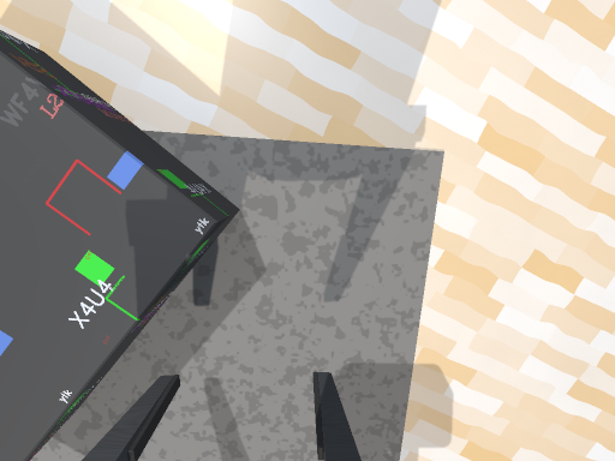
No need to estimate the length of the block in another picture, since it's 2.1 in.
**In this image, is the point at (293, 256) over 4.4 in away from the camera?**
Yes.

